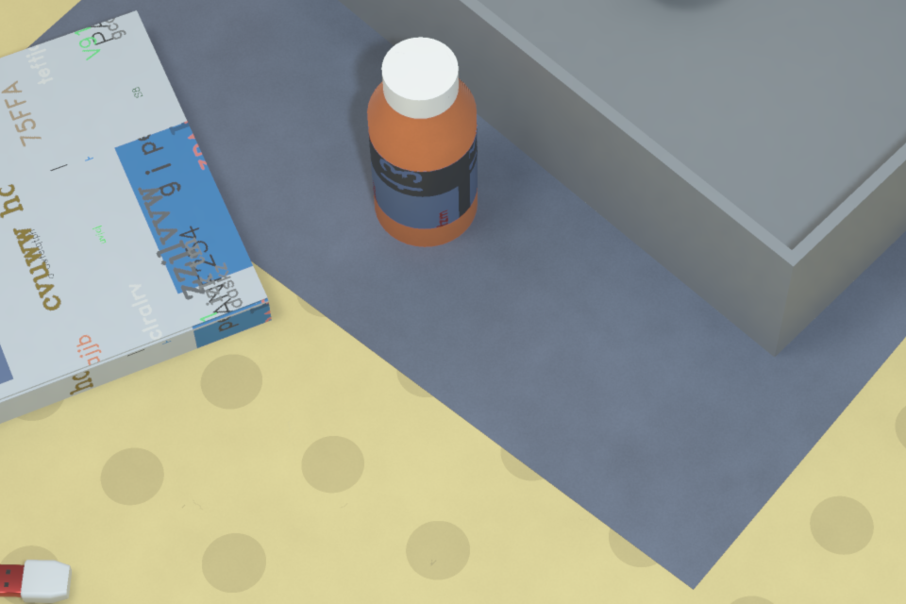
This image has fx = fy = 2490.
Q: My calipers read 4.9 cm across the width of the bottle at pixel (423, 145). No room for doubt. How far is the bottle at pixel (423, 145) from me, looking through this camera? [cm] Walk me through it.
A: Physical span = 4.9 cm (your figure)
Endpoints: (370, 144), (477, 139)
Span in pixels = √((477 − 370)² + (144 − 139)²) = 107 px
Distance = focal length × physical span / span in pixels = 2490 × 4.9 / 107 = 114.0 cm
